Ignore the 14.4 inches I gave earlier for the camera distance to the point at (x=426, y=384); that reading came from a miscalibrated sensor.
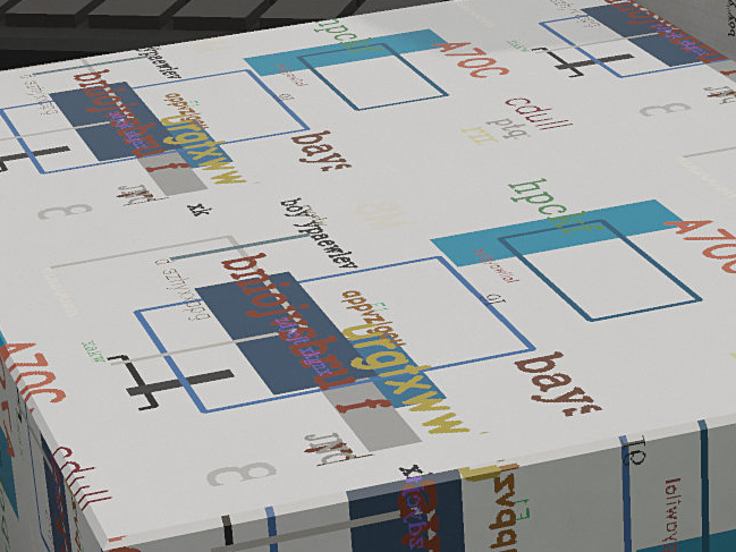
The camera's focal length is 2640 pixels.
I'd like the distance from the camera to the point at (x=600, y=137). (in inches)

about 14.7 inches

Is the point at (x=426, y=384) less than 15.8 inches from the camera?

yes

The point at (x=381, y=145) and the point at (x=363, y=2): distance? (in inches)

about 7.4 inches

